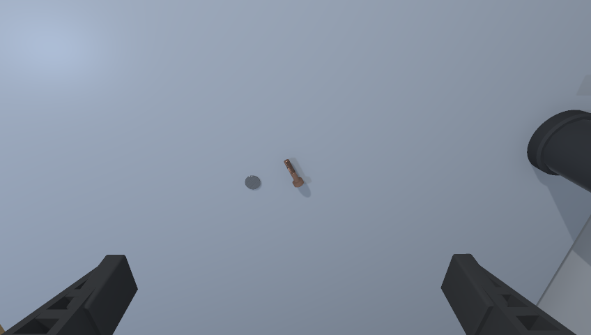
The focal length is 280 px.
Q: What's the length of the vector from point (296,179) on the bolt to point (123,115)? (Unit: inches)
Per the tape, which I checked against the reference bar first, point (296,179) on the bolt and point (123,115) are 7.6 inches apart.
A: From what you told me, 7.6 inches.
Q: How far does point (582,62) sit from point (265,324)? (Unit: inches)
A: It comes to 20.2 inches.
